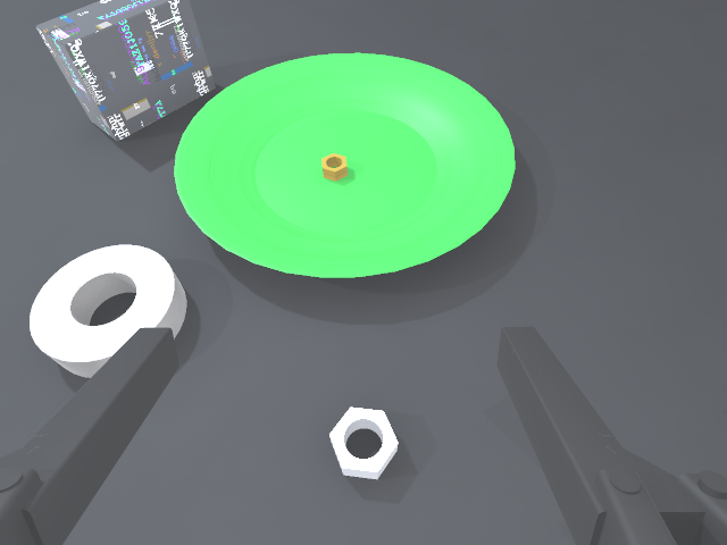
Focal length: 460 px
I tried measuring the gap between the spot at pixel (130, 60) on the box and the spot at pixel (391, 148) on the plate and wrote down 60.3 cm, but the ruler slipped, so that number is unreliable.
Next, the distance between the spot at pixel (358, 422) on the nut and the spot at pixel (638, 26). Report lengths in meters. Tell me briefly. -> Roughly 0.446m in a straight line.
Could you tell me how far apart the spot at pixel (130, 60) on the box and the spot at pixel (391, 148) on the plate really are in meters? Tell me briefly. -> Just about 0.187m.
